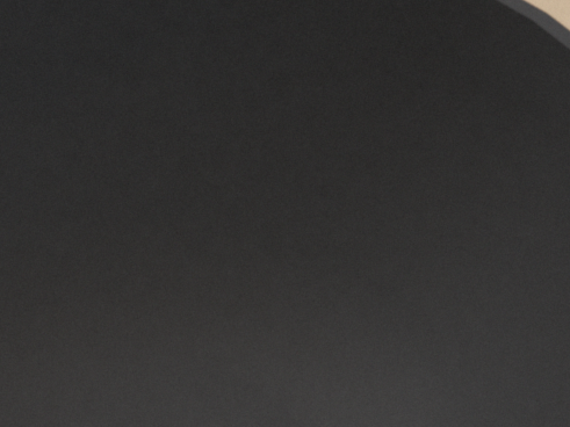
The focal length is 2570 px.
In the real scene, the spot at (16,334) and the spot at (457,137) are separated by 7 cm, point to point.
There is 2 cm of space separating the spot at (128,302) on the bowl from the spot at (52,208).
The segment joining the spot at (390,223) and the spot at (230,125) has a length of 3 cm.
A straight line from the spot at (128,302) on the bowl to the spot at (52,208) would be 2 cm long.
